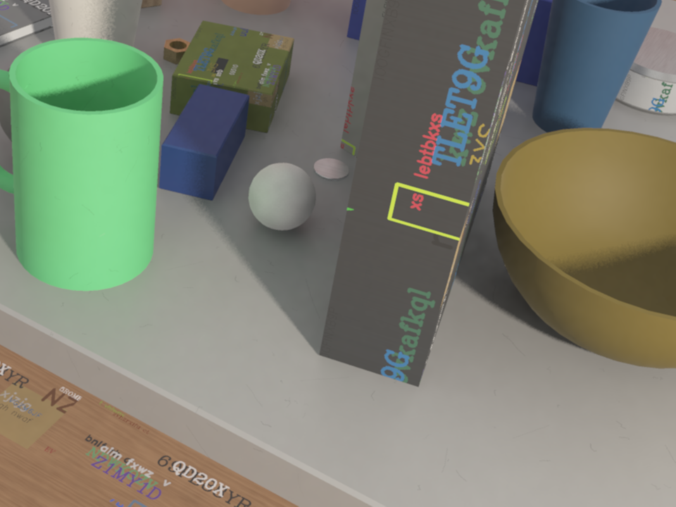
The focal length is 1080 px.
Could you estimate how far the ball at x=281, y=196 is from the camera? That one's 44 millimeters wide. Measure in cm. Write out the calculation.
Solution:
Actual size ≈ 4.4 cm (given)
Edges: (258, 172), (305, 219)
Apparent size = √((305 − 258)² + (219 − 172)²) = 66 px
Distance = focal length × actual size / apparent size = 1080 × 4.4 / 66 = 72.0 cm
